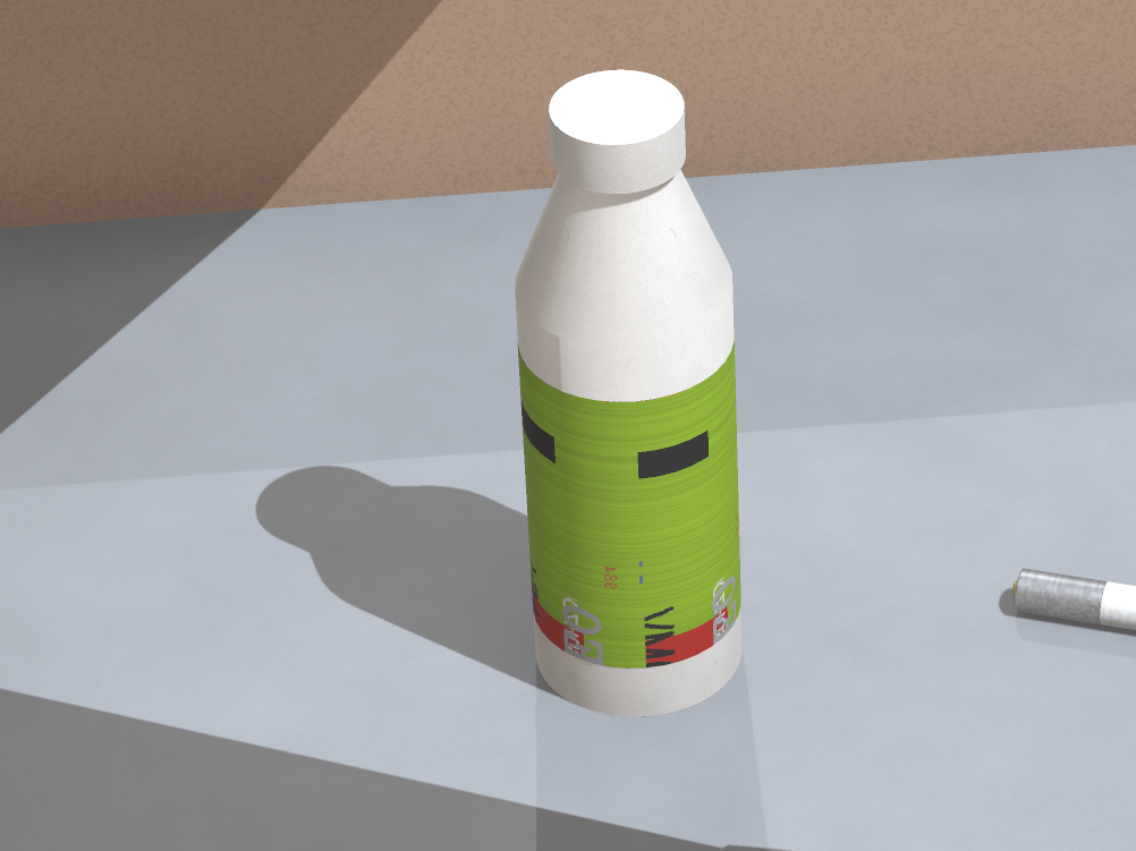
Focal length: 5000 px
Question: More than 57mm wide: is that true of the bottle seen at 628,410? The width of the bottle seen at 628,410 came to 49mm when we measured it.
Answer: no

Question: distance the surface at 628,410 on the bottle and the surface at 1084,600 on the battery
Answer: 137mm

